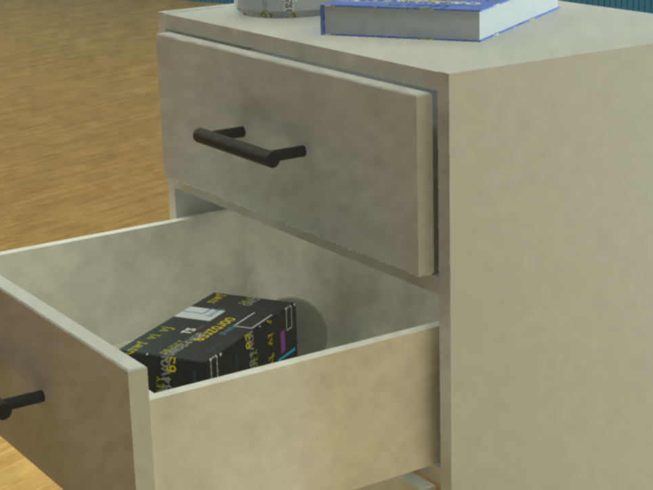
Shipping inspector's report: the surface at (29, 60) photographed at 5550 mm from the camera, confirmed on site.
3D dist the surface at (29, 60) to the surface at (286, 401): 4560 mm
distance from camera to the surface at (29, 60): 5550 mm
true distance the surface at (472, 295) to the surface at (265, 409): 194 mm
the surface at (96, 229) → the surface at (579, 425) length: 2122 mm
